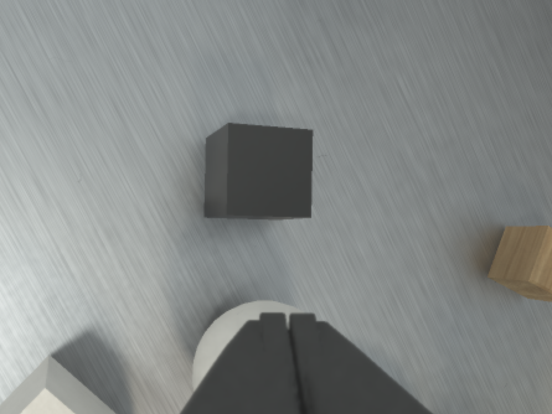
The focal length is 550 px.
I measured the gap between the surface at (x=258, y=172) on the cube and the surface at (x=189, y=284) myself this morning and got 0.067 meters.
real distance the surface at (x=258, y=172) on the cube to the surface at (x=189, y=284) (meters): 0.067
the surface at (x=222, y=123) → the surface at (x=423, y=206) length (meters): 0.121
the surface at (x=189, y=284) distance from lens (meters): 0.262
